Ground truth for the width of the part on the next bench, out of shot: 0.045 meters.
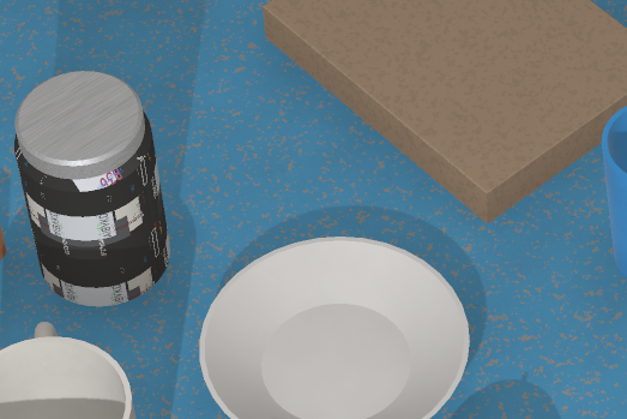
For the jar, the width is 0.07 meters.
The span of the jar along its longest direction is 0.14 meters.
